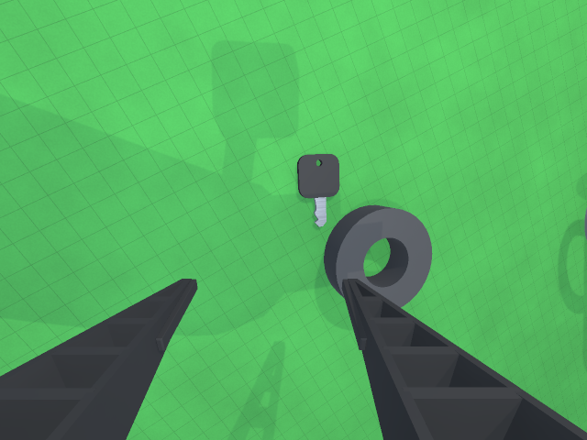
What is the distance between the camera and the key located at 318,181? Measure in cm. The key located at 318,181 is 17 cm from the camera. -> 17
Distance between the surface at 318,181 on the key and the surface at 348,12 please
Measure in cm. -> 10.3
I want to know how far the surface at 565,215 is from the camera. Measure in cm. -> 24.2
